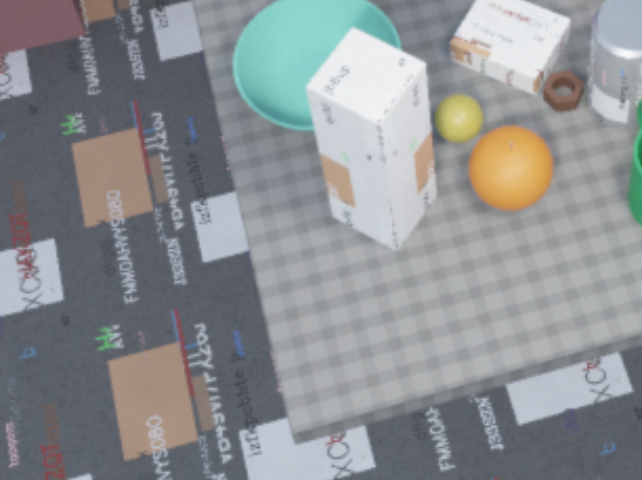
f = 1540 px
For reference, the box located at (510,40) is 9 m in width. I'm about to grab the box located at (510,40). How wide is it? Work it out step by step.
9 m can't be right, so I'll go by the picture.
Distance ≈ 139.1 cm
Endpoints: (463, 20), (554, 58)
Size in the image = sqrt((554 - 463)^2 + (58 - 20)^2) = 99 px
Real size = distance * size in the image / focal length = 139.1 * 99 / 1540 = 8.9 cm
